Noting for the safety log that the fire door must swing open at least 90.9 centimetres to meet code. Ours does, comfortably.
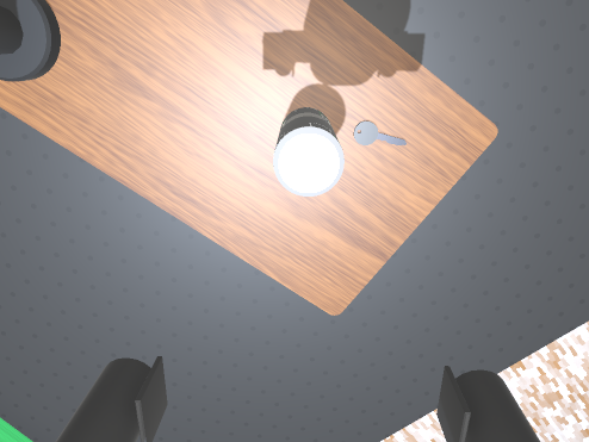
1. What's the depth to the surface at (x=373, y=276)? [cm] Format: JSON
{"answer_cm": 50.1}
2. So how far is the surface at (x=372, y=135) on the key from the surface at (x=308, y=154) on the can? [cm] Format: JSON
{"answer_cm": 14.7}
